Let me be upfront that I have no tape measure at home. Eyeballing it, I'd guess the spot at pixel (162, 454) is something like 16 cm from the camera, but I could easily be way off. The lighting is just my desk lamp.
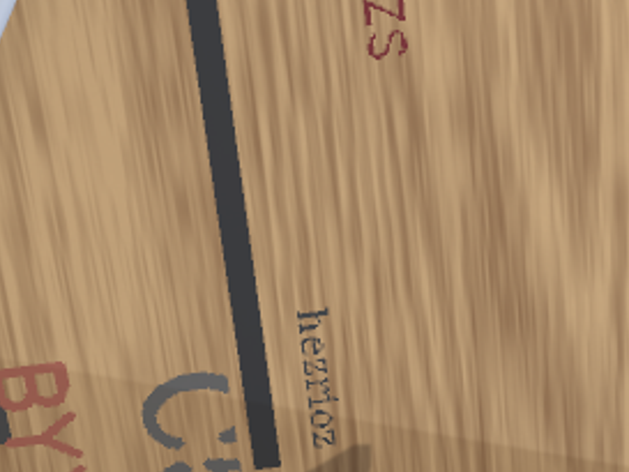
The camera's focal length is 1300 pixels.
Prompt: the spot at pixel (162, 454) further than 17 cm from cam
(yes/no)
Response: Yes

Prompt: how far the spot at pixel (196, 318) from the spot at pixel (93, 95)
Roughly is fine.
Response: 4 cm

